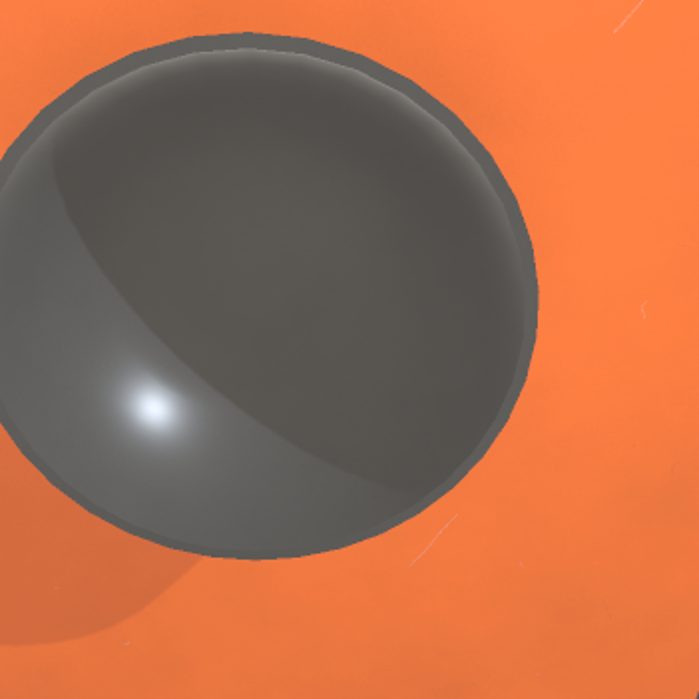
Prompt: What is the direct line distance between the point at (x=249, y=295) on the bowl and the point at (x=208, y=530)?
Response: 6.4cm

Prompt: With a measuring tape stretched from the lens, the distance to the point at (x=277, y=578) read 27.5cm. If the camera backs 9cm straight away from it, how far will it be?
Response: 36.5cm

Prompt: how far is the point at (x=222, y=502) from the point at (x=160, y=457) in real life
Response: 2.2cm

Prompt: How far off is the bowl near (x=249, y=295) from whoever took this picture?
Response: 22.2cm

